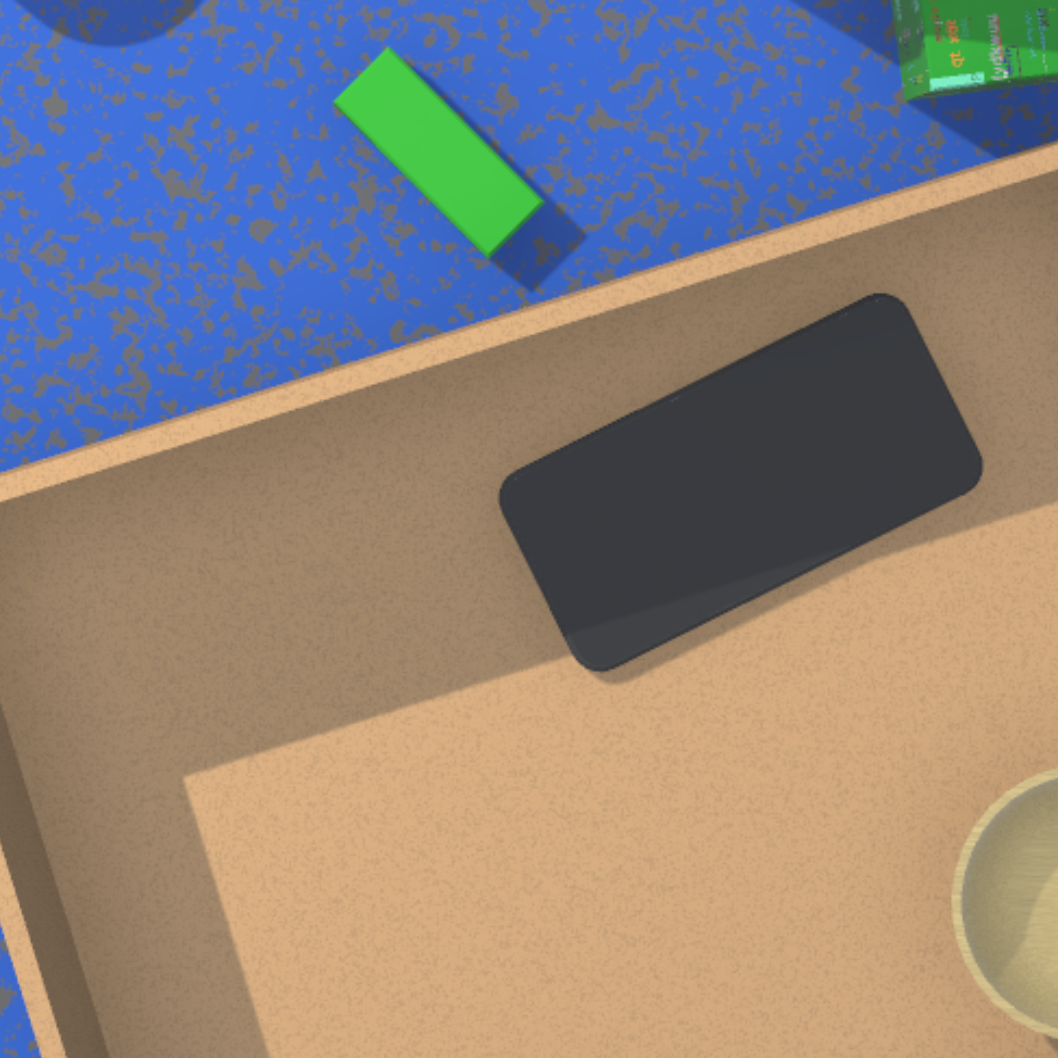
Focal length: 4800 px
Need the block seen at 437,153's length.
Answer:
About 0.07m.
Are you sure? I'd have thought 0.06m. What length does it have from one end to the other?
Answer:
About 0.07m.
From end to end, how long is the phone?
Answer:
About 0.14m.
